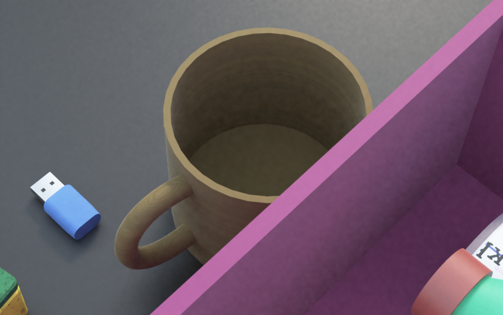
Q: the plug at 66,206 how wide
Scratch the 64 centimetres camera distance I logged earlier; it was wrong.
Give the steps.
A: Depth ≈ 50.9 cm
Opposite edges: (52, 217), (77, 191)
Size in pixels = √((77 - 52)² + (217 - 191)²) = 36 px
Focal length ≈ 1110 px
Physical size = depth · size in pixels / focal length = 50.9 · 36 / 1110 = 1.7 cm
